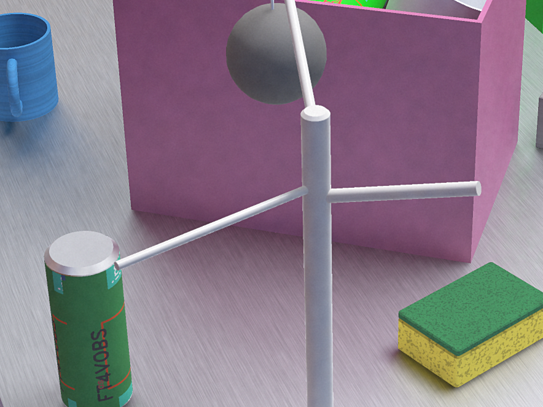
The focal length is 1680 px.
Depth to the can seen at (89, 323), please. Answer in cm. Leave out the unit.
117.7
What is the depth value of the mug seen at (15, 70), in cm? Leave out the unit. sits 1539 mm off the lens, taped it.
153.9
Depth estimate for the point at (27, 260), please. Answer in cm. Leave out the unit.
139.8
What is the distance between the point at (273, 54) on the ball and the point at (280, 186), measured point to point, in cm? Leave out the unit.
33
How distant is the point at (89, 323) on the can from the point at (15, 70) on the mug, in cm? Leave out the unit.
43.1
